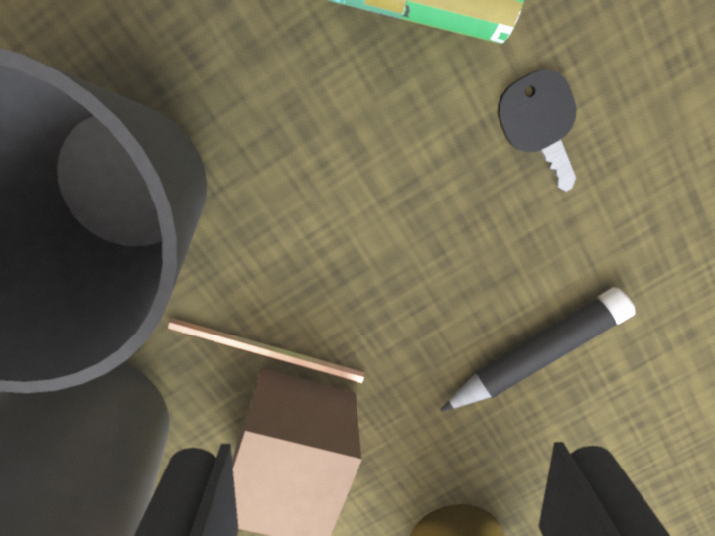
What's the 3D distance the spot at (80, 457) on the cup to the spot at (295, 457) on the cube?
2.6 inches

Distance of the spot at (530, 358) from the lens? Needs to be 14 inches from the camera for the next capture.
7.8 inches

